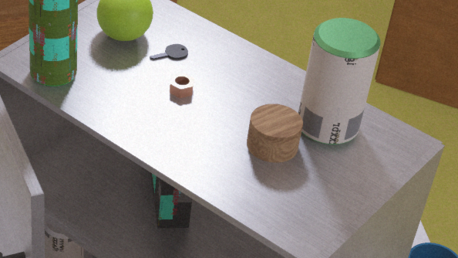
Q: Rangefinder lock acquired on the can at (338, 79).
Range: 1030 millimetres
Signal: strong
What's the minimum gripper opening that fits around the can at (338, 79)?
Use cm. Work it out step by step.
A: Depth ≈ 103.0 cm, as given
Edges: (305, 74), (369, 87)
Size in the image = √((369 − 305)² + (87 − 74)²) = 65 px
Focal length ≈ 1070 px
Physical size = depth × size in the image / focal length = 103.0 × 65 / 1070 = 6.3 cm
